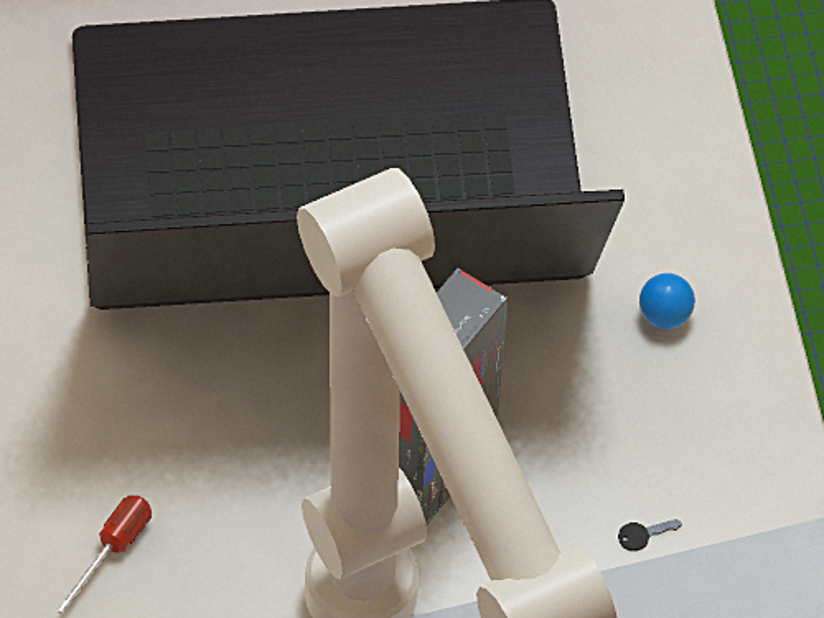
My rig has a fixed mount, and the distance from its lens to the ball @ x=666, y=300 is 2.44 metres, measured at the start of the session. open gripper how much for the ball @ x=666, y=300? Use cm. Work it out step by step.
Distance = 244.0 cm (as stated)
Edge pixels: (648, 320), (686, 281)
Size in pixels = √((686 - 648)² + (320 - 281)²) = 54 px
Focal length ≈ 4530 px
Real size = distance · size in pixels / focal length = 244.0 · 54 / 4530 = 2.9 cm
